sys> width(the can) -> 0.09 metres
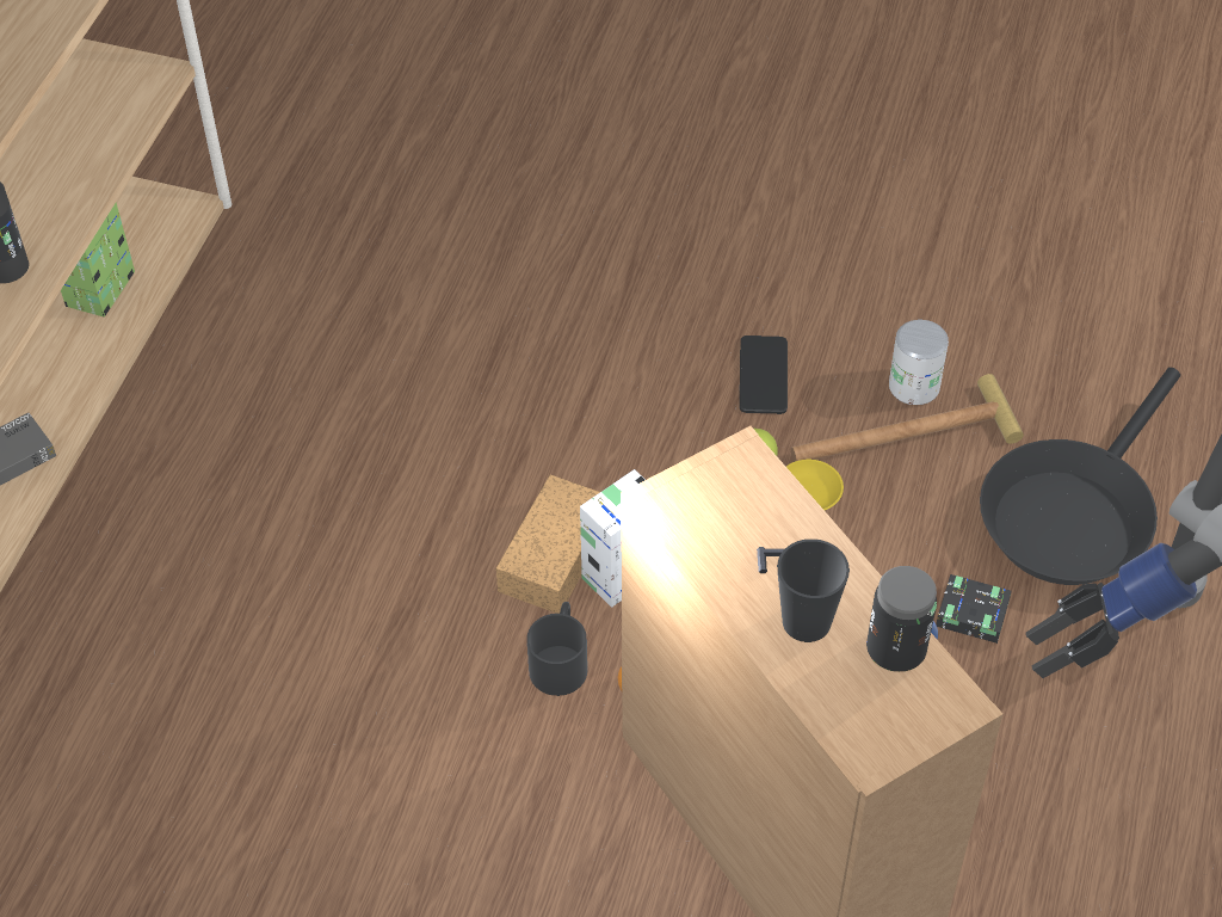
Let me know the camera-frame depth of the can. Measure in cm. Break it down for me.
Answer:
True span = 9.0 cm (from the question)
Edges: (893, 358), (942, 366)
Span in pixels = sqrt((942 - 893)**2 + (366 - 358)**2) = 50 px
Focal length ~ 2110 px
Depth = focal length * true span / span in pixels = 2110 * 9.0 / 50 = 379.8 cm
